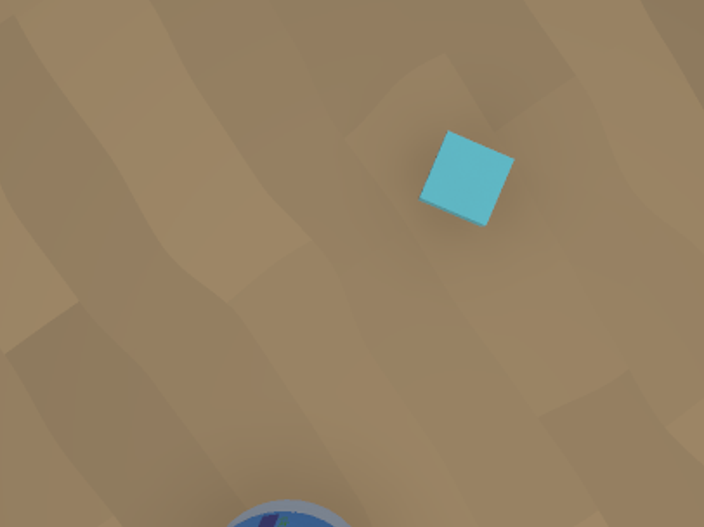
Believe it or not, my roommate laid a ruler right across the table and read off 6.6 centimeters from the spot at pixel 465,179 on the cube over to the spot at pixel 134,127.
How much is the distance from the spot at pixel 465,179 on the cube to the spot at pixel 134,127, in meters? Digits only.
0.066

